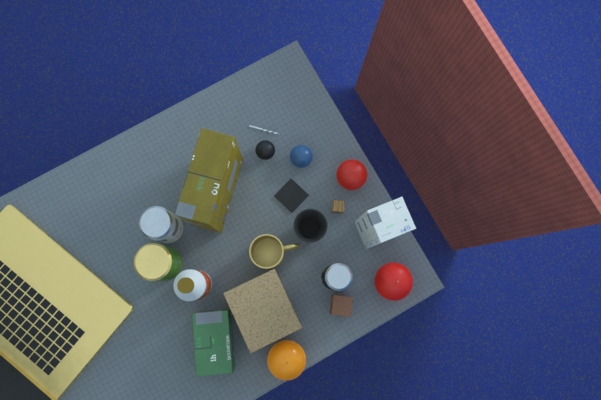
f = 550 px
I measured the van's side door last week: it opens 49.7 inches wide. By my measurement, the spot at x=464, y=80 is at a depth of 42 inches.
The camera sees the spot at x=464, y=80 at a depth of 42 inches.
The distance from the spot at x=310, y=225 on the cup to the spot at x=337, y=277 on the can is 6.2 inches.
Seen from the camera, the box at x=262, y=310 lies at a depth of 38.6 inches.
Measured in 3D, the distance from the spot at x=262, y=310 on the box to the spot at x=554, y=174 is 22 inches.
